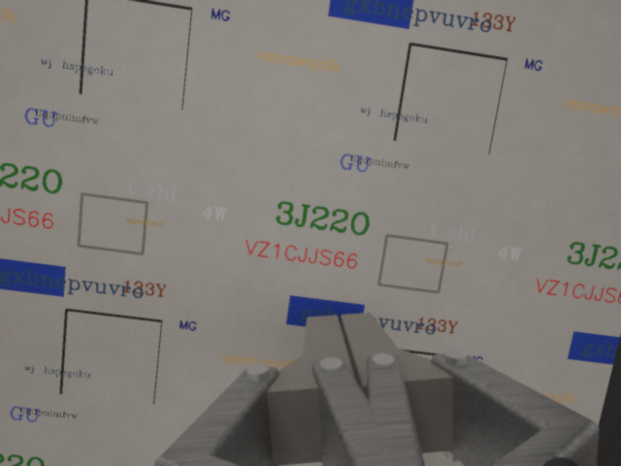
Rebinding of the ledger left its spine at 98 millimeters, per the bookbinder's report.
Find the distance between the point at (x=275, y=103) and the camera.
around 102 millimeters

